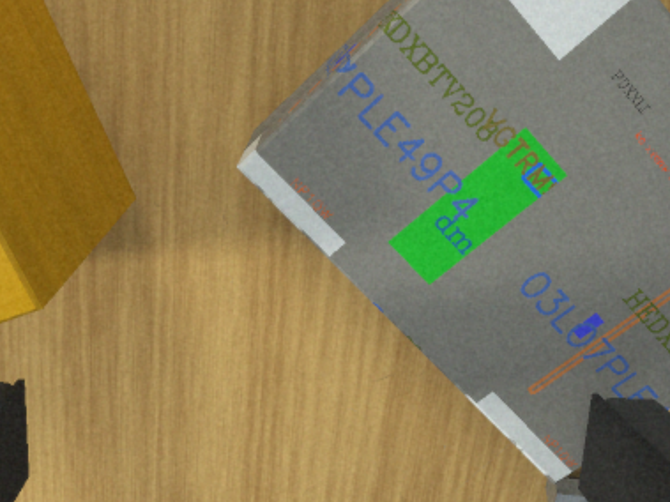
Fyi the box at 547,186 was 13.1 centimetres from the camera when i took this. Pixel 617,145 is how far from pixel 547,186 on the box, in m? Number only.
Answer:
0.014
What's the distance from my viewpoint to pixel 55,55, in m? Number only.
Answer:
0.146
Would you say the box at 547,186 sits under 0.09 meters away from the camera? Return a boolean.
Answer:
False
